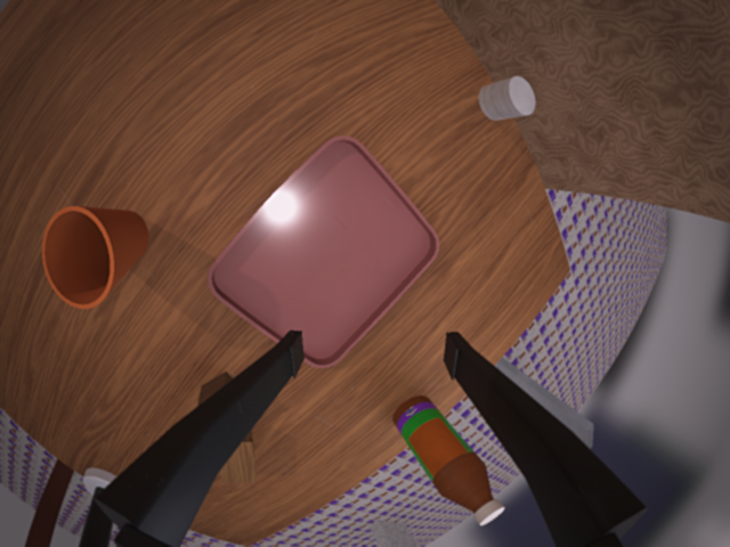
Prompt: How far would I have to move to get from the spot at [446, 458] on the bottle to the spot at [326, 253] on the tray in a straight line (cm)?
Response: I get 24.5 centimetres.

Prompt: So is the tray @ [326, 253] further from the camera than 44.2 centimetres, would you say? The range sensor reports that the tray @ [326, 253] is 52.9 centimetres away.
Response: Yes.

